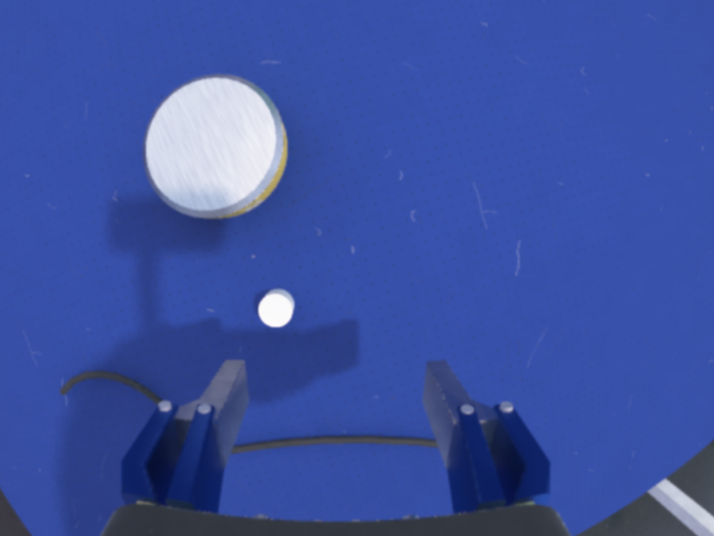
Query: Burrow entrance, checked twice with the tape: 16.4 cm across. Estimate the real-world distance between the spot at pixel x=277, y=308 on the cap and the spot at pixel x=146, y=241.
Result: ~10.1 cm
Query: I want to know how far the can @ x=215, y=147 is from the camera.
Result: That's 20 cm.
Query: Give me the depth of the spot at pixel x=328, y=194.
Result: 24.3 cm.
